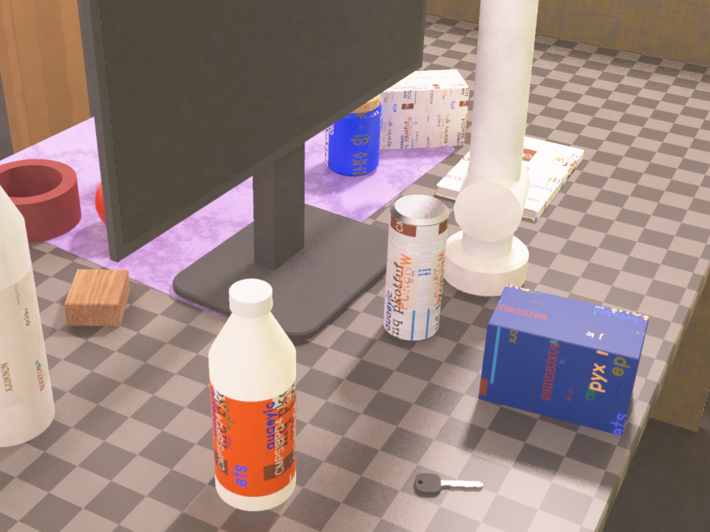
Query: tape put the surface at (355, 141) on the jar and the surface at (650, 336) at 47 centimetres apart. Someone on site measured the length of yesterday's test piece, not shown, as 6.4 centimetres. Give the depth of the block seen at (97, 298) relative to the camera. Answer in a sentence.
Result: It's 108.9 centimetres away.
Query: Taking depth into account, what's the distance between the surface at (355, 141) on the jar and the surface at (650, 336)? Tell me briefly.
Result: 47 centimetres, as you mentioned.
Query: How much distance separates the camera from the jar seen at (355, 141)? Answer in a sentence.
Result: The depth is 136.6 centimetres.
